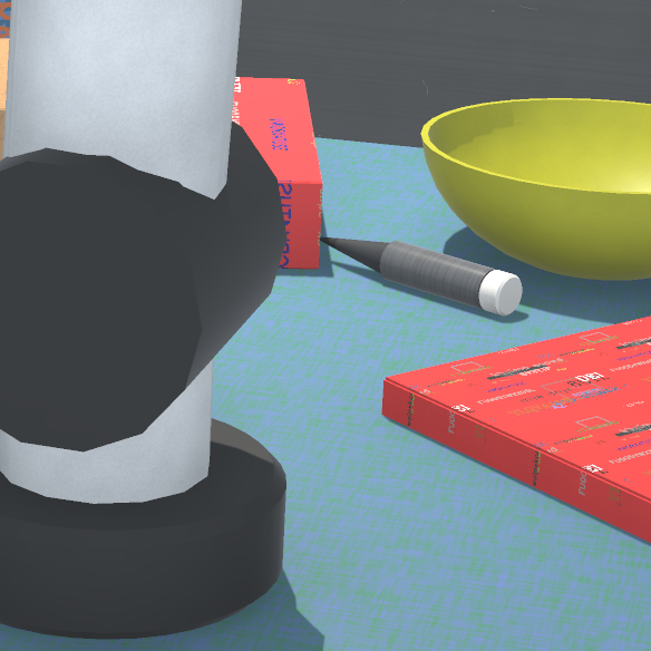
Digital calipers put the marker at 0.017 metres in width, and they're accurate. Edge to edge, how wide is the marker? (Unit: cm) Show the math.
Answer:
True size ≈ 1.7 cm, as given
Answer: 1.7 cm
